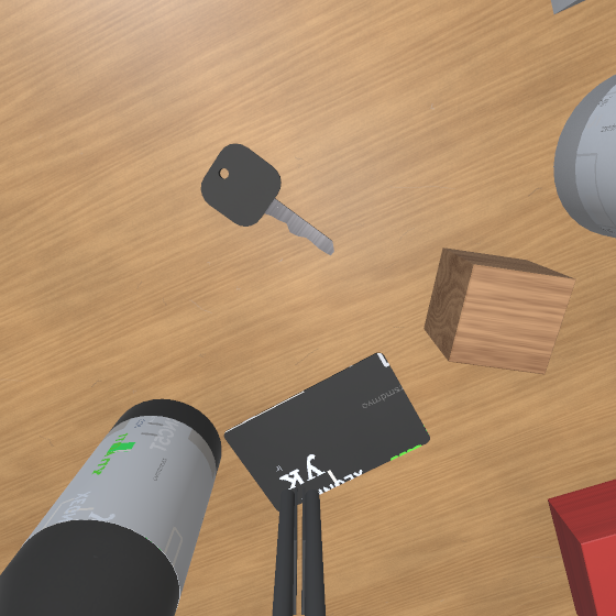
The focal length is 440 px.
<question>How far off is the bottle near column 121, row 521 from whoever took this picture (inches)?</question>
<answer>I'd estimate 5.3 inches.</answer>
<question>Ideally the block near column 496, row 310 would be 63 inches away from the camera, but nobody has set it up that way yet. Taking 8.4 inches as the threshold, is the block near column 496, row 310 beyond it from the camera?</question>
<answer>no</answer>
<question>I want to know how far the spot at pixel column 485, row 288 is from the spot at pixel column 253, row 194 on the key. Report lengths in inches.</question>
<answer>Approximately 3.7 inches.</answer>
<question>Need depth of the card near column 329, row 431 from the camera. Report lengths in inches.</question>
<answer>Roughly 8.3 inches from the viewpoint.</answer>
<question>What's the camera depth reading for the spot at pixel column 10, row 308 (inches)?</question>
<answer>Depth: 7.6 inches.</answer>
